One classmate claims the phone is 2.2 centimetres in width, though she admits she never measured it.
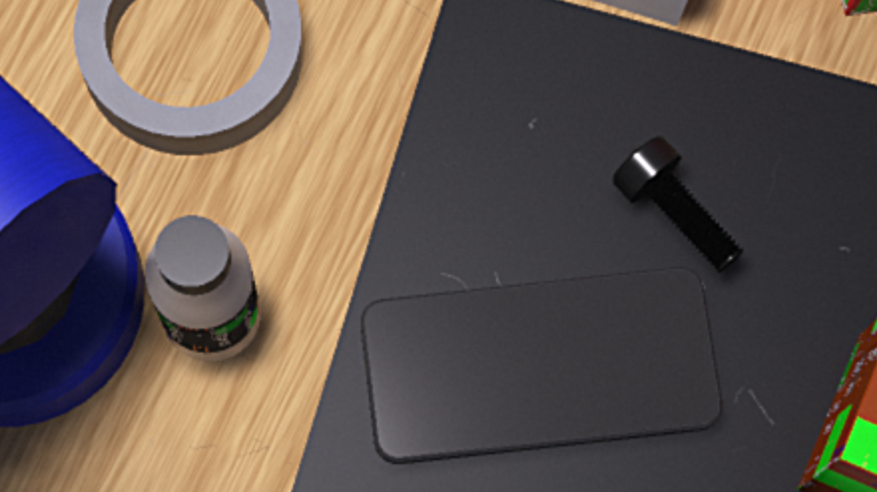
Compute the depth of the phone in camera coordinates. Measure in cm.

Approximately 78.1 centimetres.

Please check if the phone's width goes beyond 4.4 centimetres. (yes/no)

Yes.

